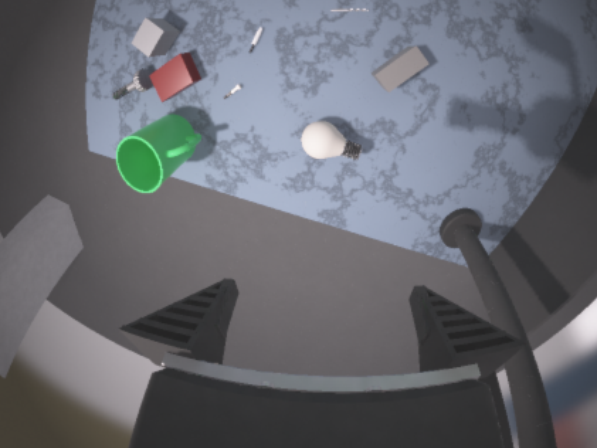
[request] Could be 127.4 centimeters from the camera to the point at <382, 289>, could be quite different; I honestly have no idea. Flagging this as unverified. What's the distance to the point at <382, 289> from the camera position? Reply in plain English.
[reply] It's roughly 151.8 centimeters from the lens.
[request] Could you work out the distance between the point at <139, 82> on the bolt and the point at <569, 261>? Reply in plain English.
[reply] Roughly 76.5 centimeters.
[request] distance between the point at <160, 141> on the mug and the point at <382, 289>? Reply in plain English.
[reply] Roughly 151.6 centimeters.
